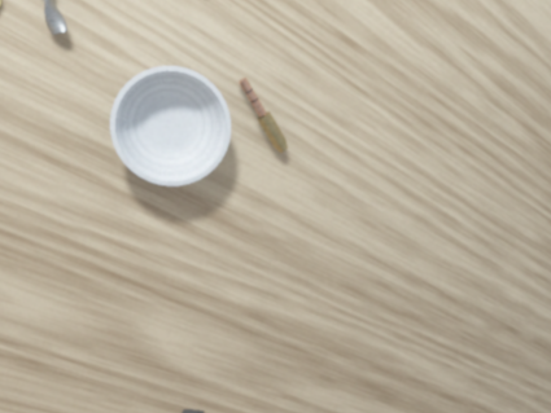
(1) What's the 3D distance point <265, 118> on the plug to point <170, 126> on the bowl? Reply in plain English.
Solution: ~6.7 cm
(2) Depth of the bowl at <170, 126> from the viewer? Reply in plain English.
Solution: The camera is 33.4 cm from the bowl at <170, 126>.
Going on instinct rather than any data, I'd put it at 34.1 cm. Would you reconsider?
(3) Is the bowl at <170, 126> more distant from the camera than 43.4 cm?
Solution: Nope
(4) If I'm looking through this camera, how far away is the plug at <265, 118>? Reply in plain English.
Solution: Maybe 34.5 cm.
